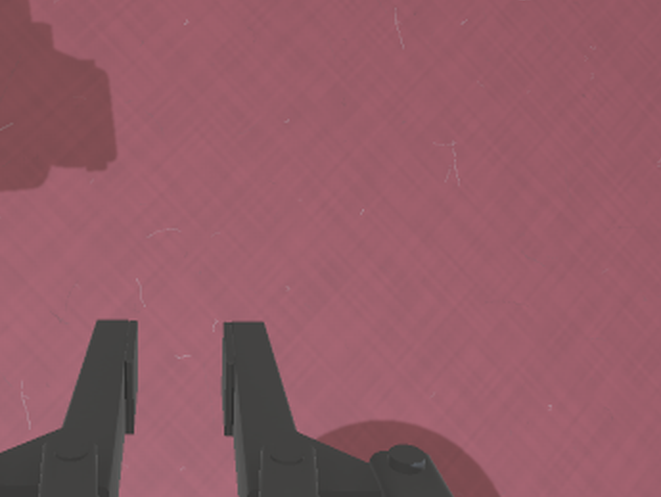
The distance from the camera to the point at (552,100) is 0.33m.
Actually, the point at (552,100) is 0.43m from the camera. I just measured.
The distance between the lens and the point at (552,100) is 0.43m.
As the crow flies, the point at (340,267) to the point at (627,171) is 0.13m.
